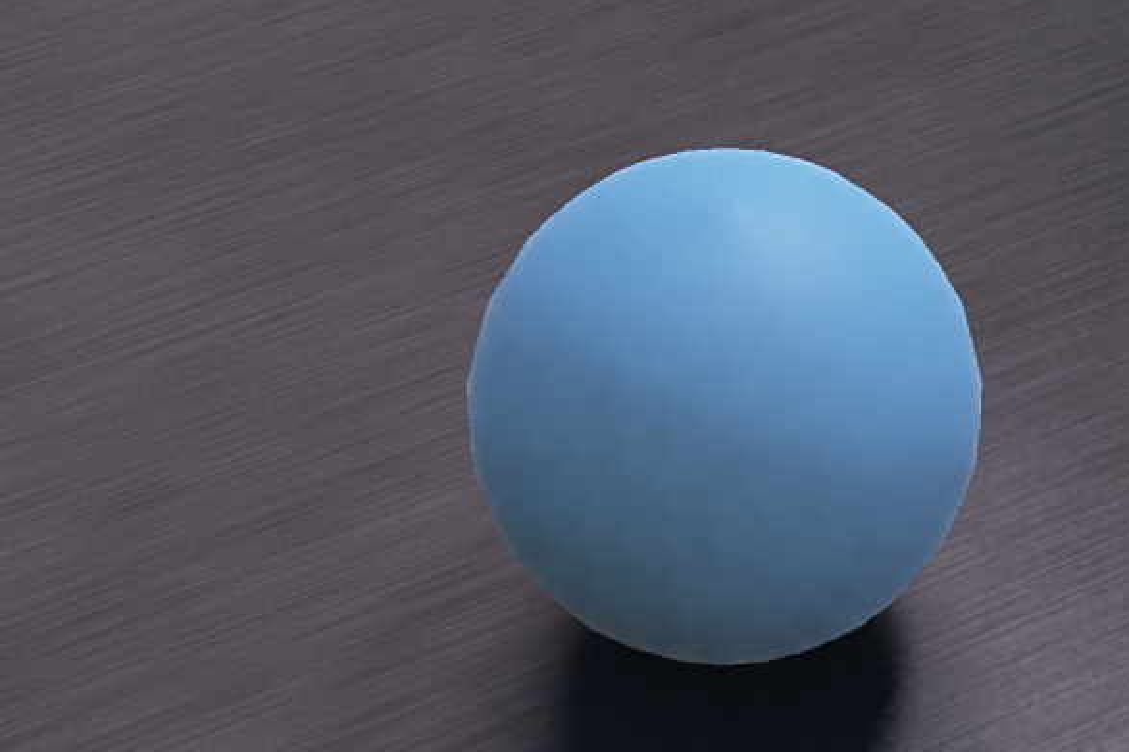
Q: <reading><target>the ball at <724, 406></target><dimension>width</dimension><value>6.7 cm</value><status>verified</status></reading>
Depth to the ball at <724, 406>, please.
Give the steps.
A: Physical size = 6.7 cm (as stated)
Opposite edges: (470, 406), (979, 406)
Size in pixels = 979 - 470 = 509 px
Focal length ≈ 3360 px
Distance = focal length × physical size / size in pixels = 3360 × 6.7 / 509 = 44.2 cm
